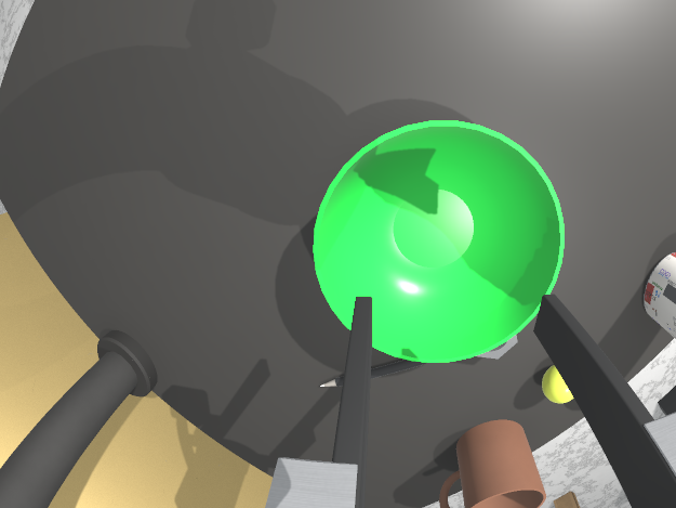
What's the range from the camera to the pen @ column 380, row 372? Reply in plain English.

The pen @ column 380, row 372 sits about 28 centimeters away.

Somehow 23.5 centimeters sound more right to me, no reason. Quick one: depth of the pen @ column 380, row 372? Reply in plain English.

About 28 centimeters from the camera.

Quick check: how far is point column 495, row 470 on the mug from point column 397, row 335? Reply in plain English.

17.8 centimeters

